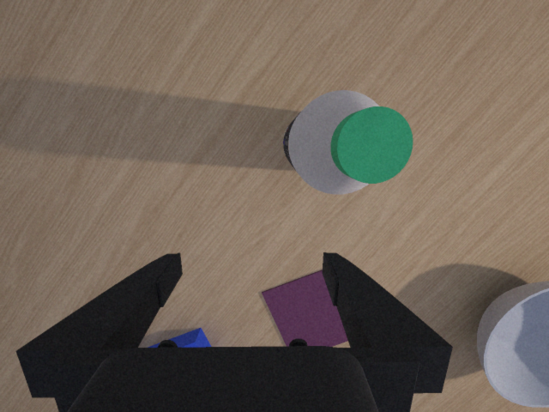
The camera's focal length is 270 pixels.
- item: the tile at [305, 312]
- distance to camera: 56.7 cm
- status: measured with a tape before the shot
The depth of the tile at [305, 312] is 56.7 cm.
